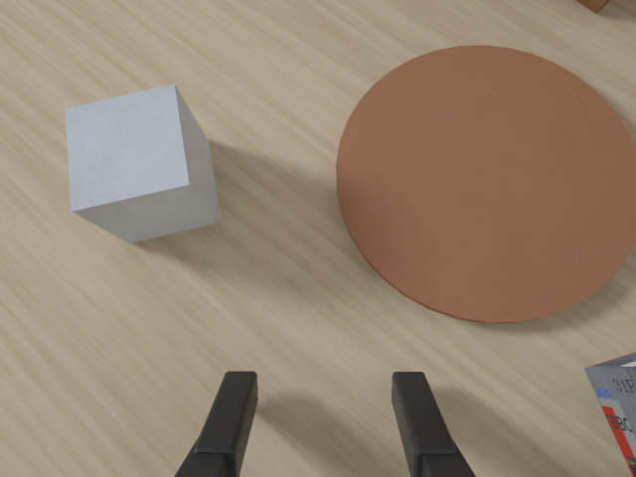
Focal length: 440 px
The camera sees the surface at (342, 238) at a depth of 13.5 centimeters.
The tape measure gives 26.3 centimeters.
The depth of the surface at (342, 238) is 26.3 centimeters.
